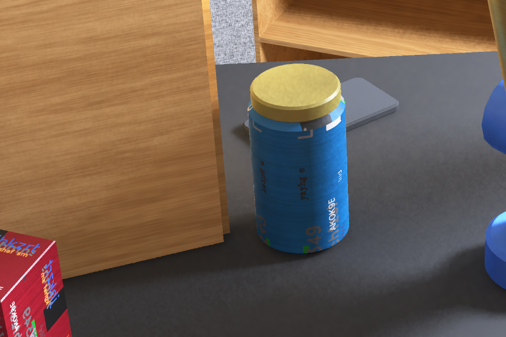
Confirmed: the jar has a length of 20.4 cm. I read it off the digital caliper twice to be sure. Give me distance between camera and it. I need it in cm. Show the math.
True span = 20.4 cm (as stated)
Endpoints: (295, 64), (301, 254)
Span in the image = √((301 - 295)² + (254 - 64)²) = 190 px
Focal length ≈ 1360 px
Distance = focal length · true span / span in the image = 1360 · 20.4 / 190 = 146.0 cm
